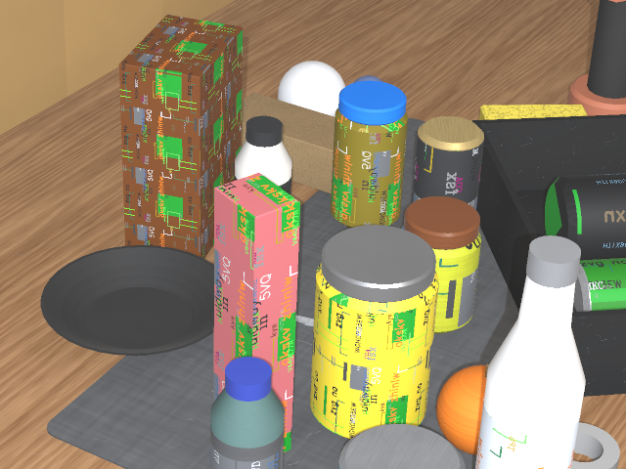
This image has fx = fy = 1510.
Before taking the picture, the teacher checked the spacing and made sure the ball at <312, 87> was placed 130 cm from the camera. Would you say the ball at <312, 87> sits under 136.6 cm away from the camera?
yes
